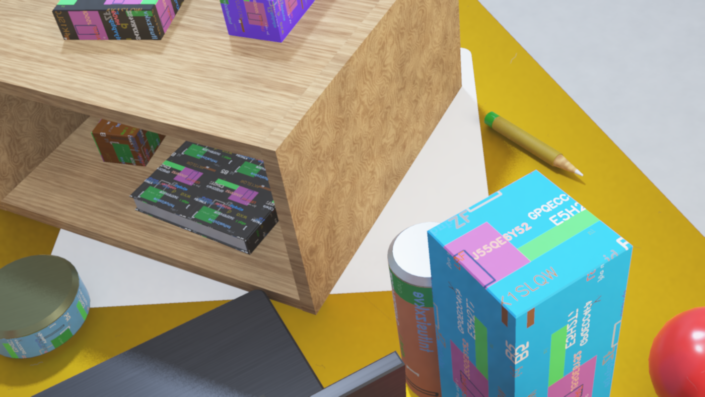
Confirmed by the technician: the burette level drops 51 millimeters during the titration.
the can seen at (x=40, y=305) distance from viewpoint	663 millimeters.
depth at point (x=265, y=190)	732 millimeters.
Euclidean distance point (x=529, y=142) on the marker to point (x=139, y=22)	349 millimeters.
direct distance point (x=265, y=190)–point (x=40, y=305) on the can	202 millimeters.
